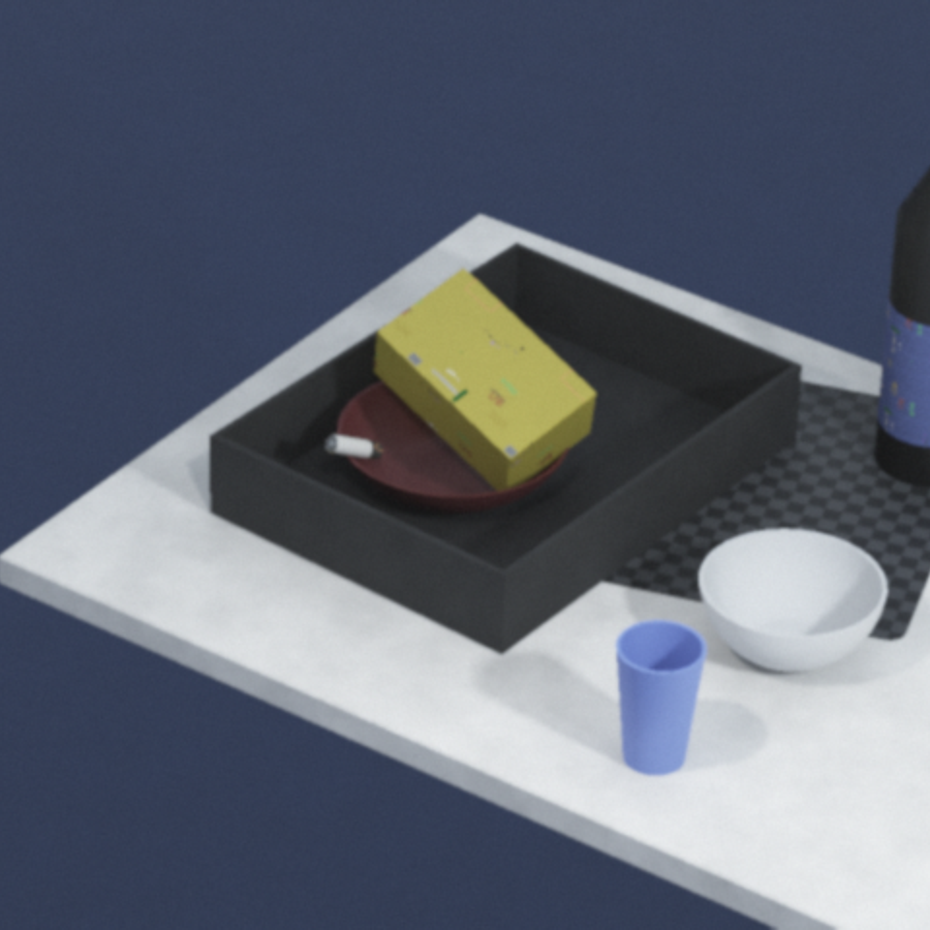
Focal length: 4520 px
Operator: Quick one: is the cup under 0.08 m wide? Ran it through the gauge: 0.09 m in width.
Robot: no
